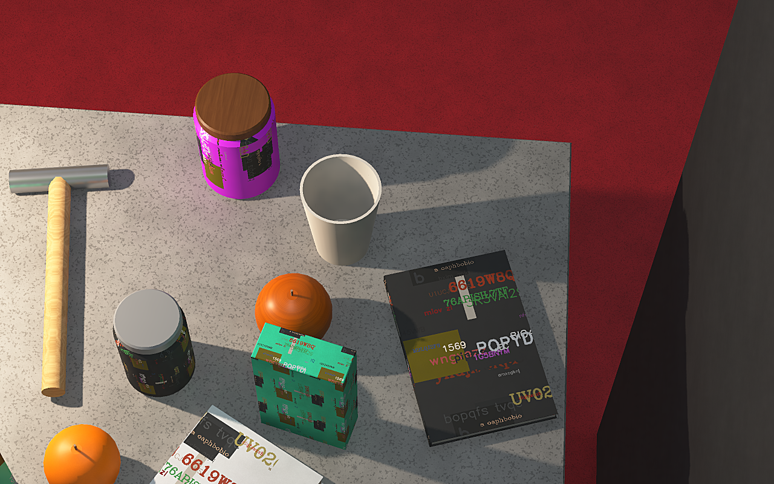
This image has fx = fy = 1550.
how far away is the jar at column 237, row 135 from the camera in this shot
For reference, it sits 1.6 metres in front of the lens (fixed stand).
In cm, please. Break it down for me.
Distance from the camera = 160.0 cm (given)
Answer: 160.0 cm
